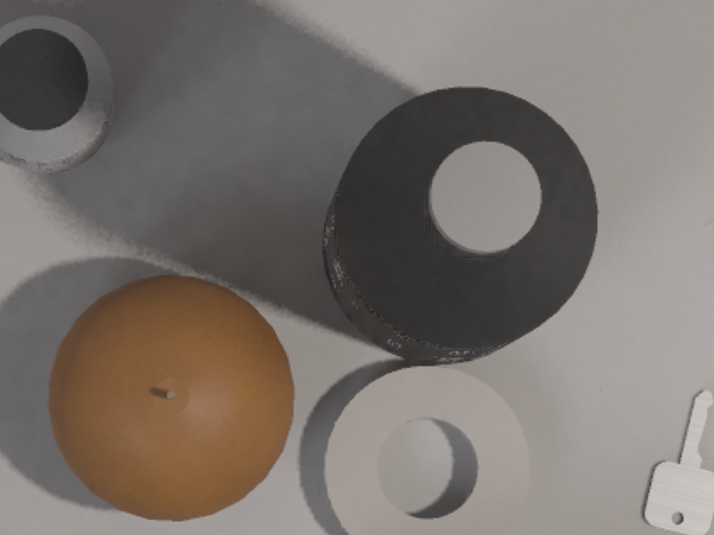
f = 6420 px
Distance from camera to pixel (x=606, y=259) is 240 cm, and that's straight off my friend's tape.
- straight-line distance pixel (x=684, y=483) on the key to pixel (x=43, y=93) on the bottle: 30 cm
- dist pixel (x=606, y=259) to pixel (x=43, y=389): 22 cm
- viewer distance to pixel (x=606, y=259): 240 cm
